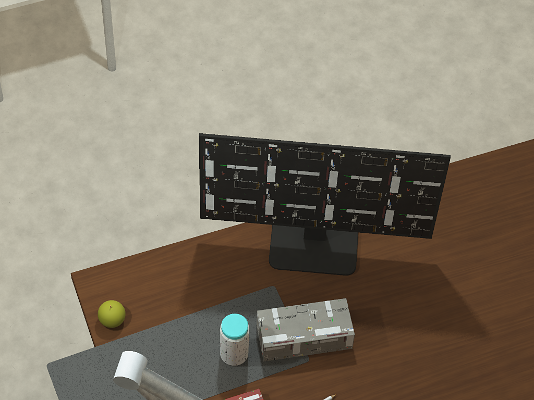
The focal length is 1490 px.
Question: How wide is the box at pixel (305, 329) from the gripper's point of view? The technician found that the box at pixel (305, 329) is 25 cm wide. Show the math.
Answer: Actual size = 25.0 cm (as stated)
Answer: 25.0 cm
